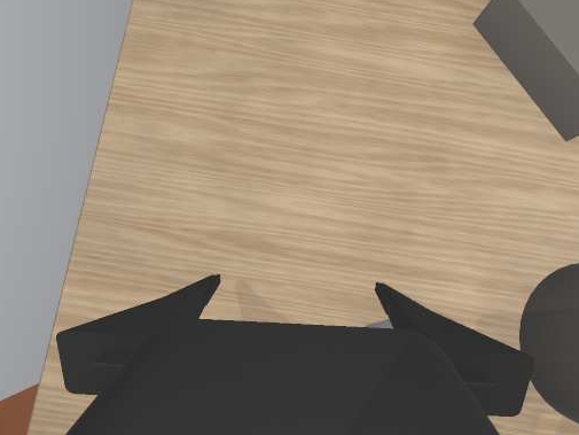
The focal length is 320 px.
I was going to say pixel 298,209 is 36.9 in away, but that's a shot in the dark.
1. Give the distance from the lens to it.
Around 7.1 in.
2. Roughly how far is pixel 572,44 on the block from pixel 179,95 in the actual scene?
roughly 8.5 in
